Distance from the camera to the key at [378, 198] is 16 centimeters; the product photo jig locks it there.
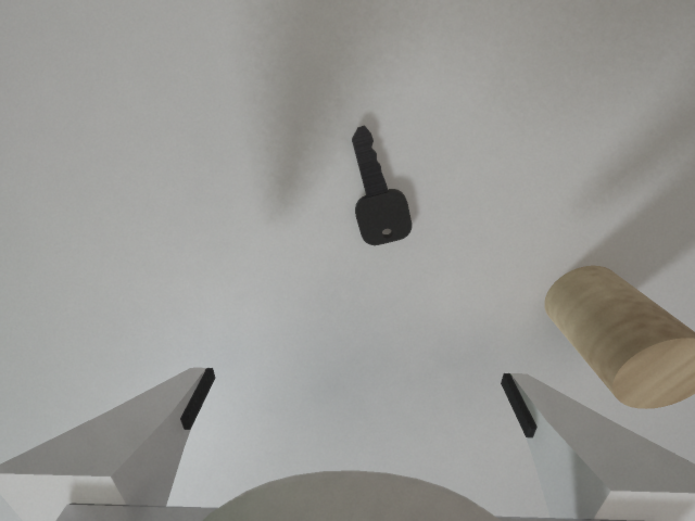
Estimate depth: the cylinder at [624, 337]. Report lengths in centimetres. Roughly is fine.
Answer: About 14 centimeters
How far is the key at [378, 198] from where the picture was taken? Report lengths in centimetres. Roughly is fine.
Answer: 16 centimeters
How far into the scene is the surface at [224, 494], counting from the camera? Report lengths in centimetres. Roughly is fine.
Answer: About 29 centimeters
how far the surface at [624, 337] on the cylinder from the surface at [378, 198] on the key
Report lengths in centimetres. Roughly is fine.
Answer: About 12 centimeters
